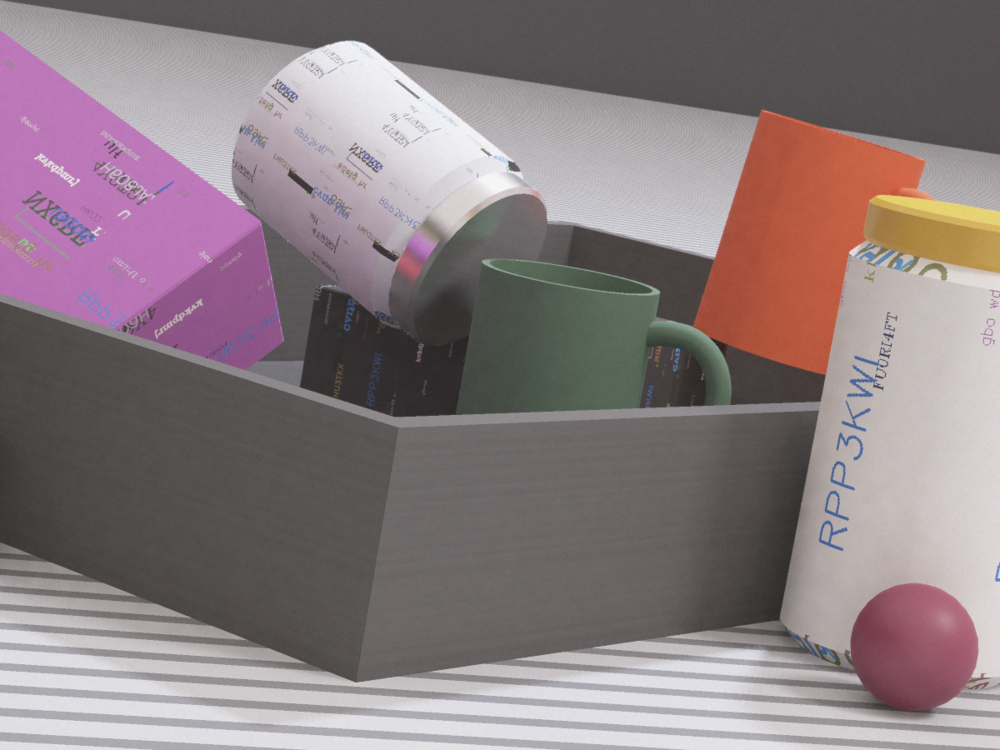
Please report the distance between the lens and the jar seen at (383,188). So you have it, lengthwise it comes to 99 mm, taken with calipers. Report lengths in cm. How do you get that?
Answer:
True size: about 9.9 cm (your figure)
Endpoints: (266, 86), (480, 269)
Apparent size = sqrt((480 - 266)^2 + (269 - 86)^2) = 282 px
Focal length: about 2810 px
Distance from the camera = focal length * true size / apparent size = 2810 * 9.9 / 282 = 98.6 cm
